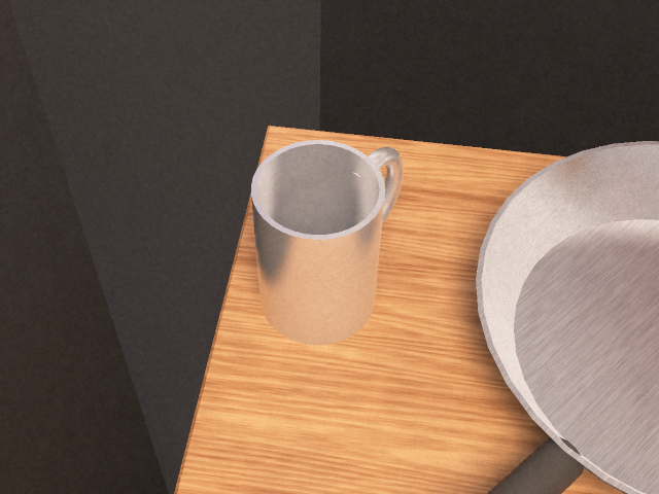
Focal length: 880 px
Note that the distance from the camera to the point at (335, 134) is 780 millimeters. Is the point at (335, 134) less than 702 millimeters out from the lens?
no
